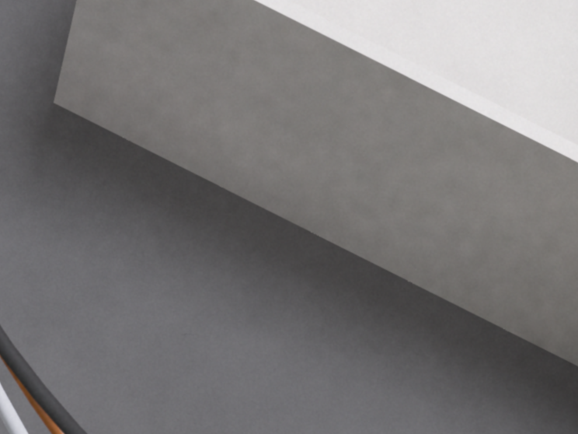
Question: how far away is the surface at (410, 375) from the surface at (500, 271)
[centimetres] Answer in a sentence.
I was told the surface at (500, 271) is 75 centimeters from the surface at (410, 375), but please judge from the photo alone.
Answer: That's roughly 5.4 centimeters.

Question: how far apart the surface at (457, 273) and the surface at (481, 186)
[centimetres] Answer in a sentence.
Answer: They're about 6.1 centimeters apart.

